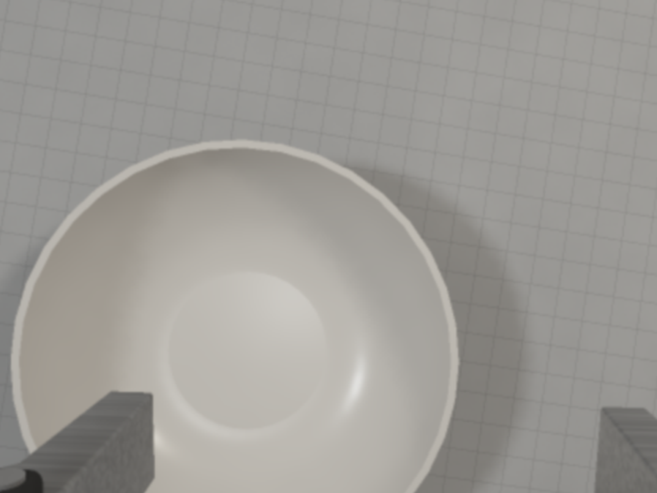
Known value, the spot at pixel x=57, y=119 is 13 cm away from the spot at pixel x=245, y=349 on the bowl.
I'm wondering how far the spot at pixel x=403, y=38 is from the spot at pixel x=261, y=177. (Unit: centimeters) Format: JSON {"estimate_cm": 9.5}
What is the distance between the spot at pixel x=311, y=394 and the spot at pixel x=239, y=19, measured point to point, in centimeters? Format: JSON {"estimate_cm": 16.9}
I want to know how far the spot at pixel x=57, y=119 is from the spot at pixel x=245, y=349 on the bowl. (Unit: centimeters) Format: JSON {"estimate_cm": 13}
